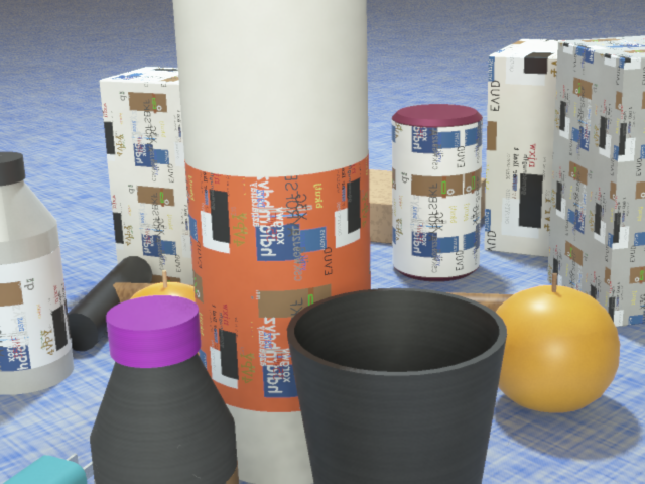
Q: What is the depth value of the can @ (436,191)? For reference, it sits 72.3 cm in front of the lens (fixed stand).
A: 72.3 cm
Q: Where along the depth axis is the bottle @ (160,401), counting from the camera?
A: Around 32.4 cm
